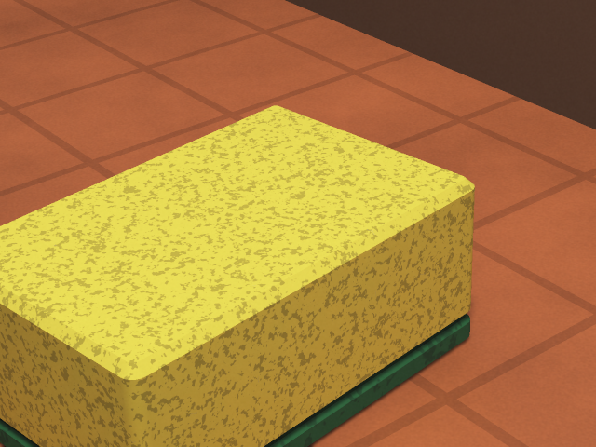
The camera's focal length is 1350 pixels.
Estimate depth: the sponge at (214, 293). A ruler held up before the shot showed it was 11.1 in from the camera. 11.1 in.
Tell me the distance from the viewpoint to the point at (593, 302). 14.1 in.
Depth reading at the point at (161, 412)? 10.5 in.
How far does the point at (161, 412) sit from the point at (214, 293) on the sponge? 1.1 in.
